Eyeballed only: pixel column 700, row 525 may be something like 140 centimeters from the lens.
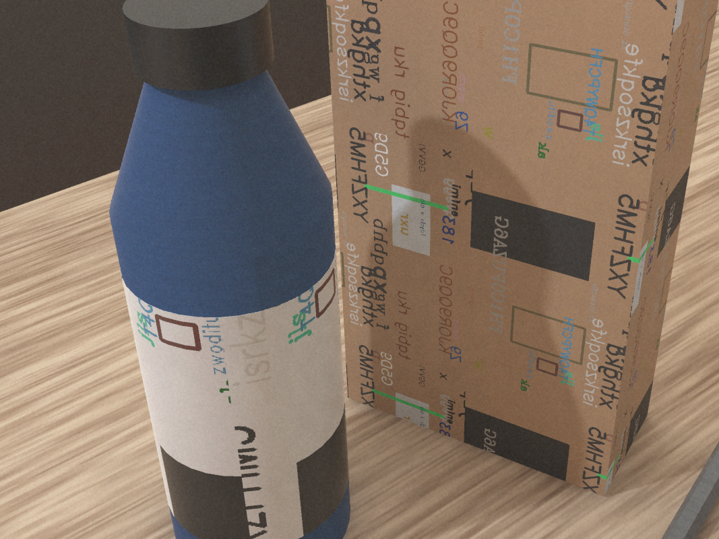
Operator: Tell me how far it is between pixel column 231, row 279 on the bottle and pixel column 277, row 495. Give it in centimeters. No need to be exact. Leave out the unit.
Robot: 7
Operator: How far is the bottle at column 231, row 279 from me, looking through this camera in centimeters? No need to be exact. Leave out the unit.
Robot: 22
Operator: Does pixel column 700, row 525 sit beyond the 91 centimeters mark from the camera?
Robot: no
